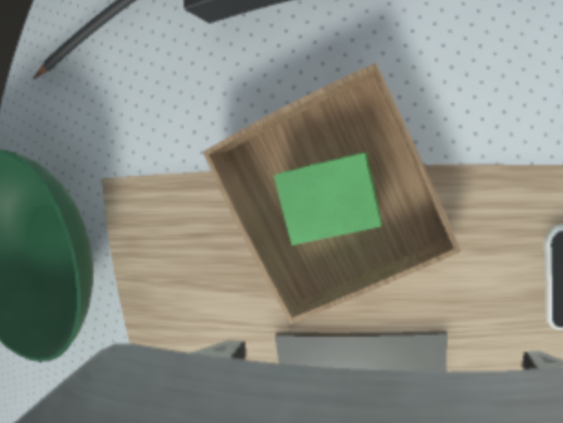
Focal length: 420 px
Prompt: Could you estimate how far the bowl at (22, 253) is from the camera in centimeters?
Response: 31.3 centimeters

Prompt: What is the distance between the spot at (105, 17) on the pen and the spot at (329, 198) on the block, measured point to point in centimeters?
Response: 19.9 centimeters

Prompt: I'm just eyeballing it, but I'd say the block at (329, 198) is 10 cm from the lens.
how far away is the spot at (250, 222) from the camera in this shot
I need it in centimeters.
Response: 24.2 centimeters

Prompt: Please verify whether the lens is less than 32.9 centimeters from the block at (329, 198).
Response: yes

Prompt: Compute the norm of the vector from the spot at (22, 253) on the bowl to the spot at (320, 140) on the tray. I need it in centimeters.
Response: 26.4 centimeters

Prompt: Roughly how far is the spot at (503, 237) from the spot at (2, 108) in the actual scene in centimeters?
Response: 39.4 centimeters

